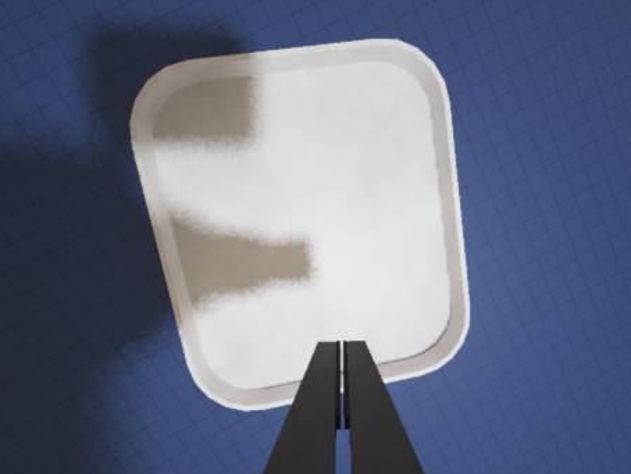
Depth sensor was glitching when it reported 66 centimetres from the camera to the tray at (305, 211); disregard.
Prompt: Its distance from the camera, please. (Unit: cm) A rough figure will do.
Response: 21 centimetres

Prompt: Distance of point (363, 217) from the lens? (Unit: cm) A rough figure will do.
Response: 21 centimetres

